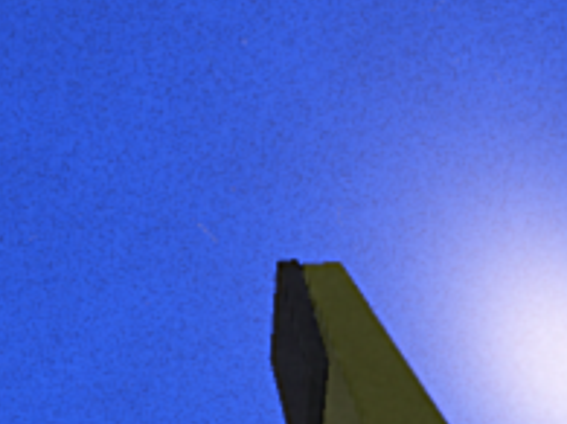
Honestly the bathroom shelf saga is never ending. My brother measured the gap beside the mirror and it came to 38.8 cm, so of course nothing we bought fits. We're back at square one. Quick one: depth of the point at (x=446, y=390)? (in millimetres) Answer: 704 millimetres
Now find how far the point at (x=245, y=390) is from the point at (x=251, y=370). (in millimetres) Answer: 12 millimetres
